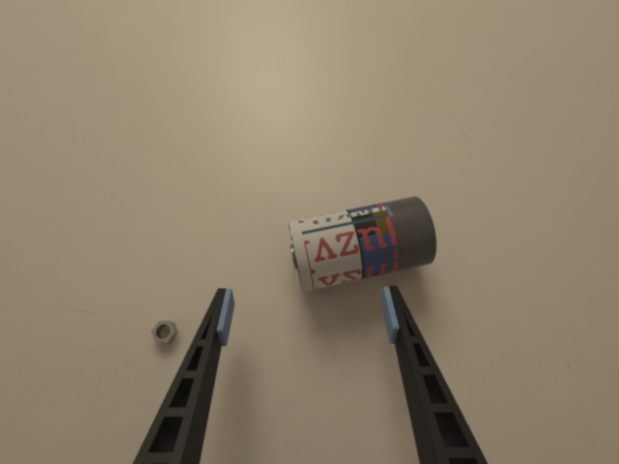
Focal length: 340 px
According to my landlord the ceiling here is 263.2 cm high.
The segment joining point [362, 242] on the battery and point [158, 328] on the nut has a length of 10.3 cm.
